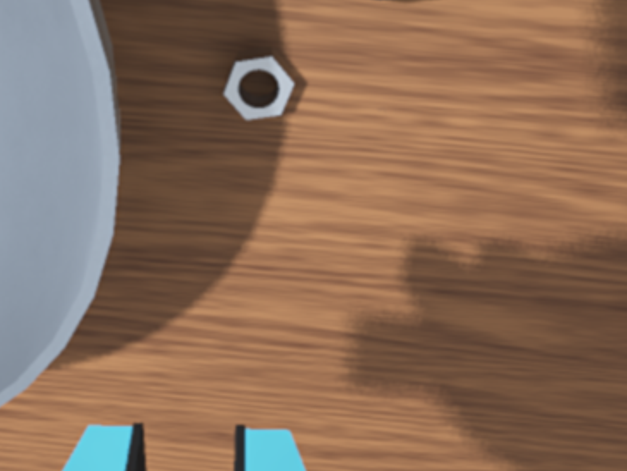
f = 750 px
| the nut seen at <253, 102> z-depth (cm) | 20.1 |
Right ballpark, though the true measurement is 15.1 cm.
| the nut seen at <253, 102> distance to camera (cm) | 15.1 |
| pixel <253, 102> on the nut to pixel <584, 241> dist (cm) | 8.2 |
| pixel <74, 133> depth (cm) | 13 |
